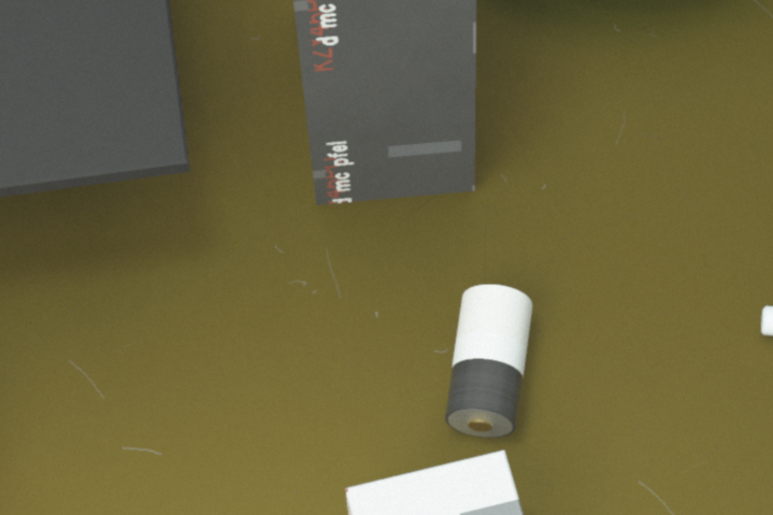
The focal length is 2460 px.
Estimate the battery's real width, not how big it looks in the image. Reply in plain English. Edge to edge, the battery spans 1 inch.
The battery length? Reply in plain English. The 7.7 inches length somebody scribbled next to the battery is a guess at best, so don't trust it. The overall length of the battery works out to 2.2 inches.
